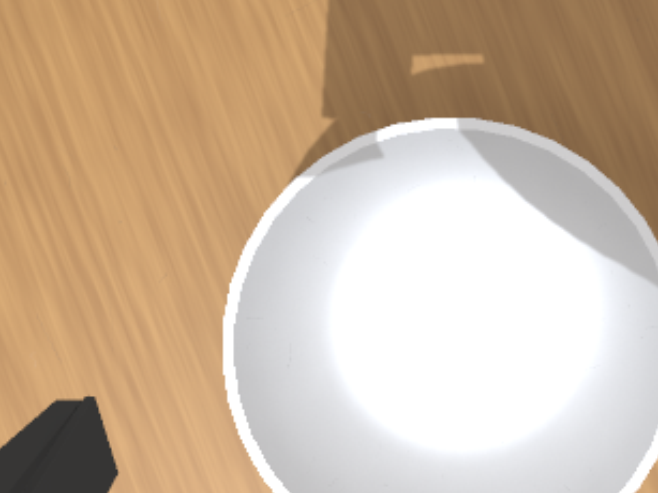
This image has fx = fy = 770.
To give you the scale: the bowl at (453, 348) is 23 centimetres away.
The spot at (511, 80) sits 22 centimetres from the camera.
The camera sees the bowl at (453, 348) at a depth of 23 centimetres.
